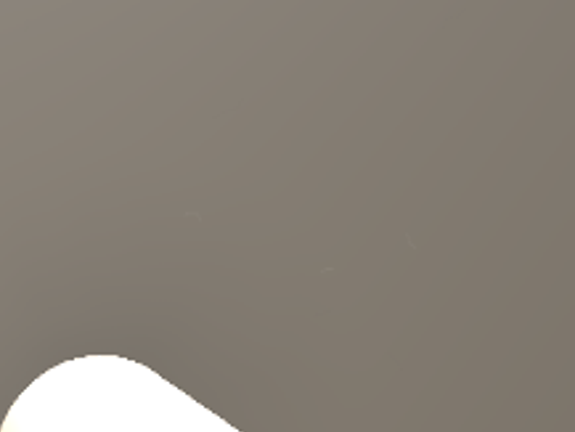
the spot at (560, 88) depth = 0.269 m
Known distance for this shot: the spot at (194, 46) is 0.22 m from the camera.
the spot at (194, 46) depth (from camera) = 0.22 m
